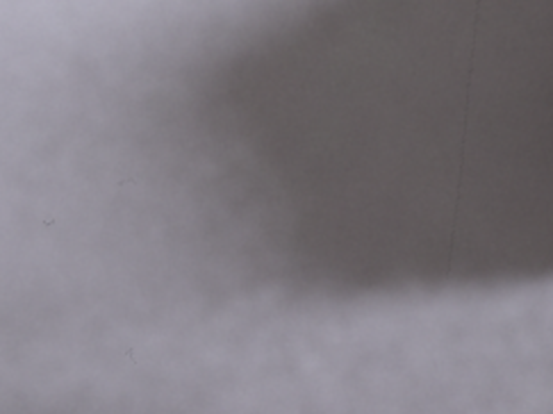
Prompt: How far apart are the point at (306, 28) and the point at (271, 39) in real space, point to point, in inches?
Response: 0.3 inches

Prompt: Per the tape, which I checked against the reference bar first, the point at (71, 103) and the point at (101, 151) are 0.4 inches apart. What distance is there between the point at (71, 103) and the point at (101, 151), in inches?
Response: 0.4 inches

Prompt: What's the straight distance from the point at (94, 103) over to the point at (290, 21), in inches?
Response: 1.5 inches

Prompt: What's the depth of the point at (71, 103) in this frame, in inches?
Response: 6.8 inches

